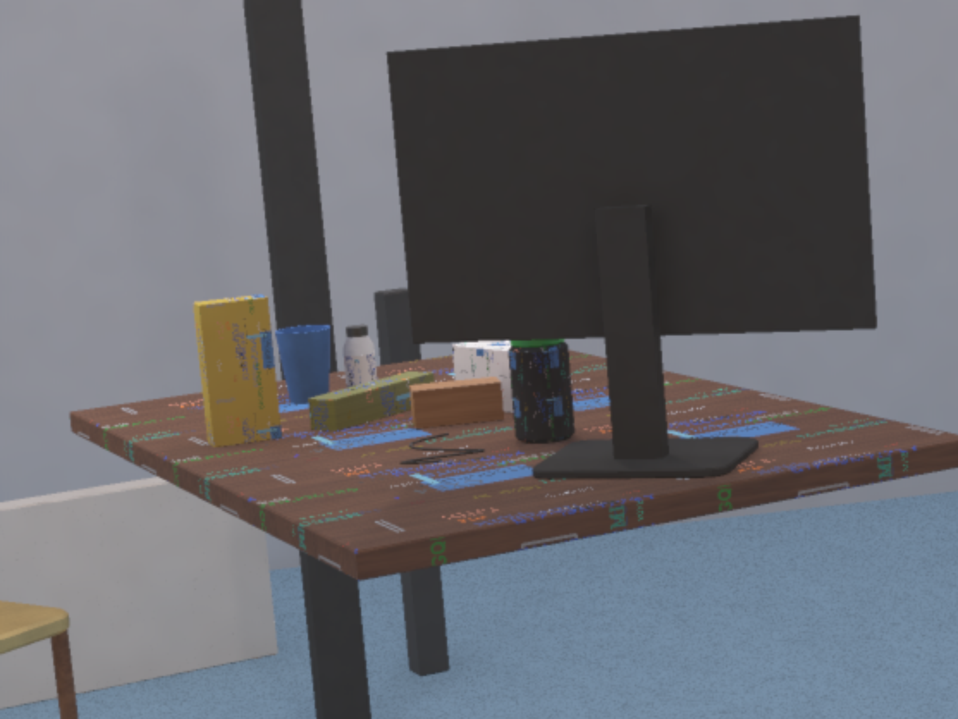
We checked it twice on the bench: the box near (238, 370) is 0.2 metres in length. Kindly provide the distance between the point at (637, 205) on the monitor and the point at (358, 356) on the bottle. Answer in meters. 0.8
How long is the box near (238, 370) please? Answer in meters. 0.2
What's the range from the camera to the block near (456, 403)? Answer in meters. 3.1
